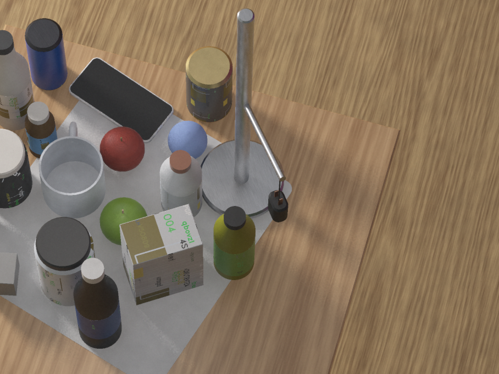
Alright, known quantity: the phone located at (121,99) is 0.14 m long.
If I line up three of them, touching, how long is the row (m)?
0.42
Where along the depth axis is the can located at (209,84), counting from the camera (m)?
3.15
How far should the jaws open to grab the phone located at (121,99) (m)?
0.07
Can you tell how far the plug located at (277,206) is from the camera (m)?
2.99
